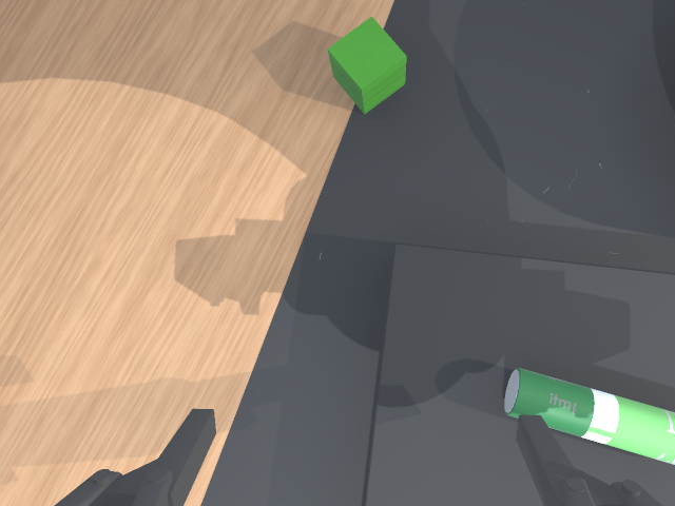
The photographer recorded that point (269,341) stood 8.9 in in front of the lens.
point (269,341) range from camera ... 8.9 in
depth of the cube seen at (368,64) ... 8.5 in
